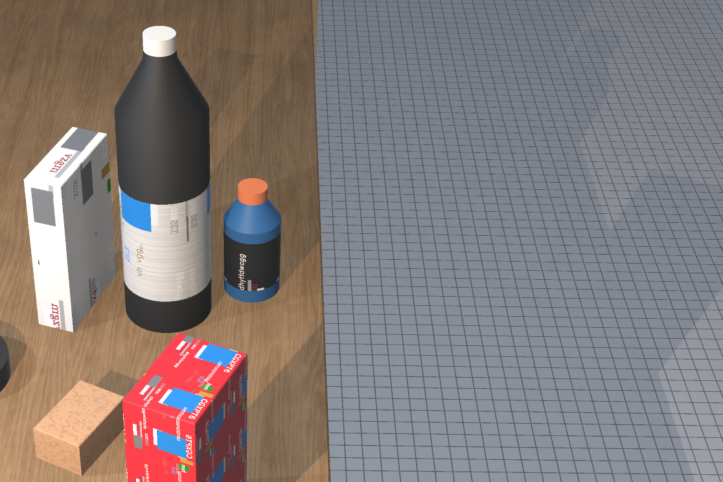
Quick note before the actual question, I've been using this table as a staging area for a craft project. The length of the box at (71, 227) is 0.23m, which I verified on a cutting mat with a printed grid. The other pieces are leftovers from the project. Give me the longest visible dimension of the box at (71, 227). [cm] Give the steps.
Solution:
Actual span: about 23.0 cm (given)
There's nothing to calculate: the length is 23.0 cm.
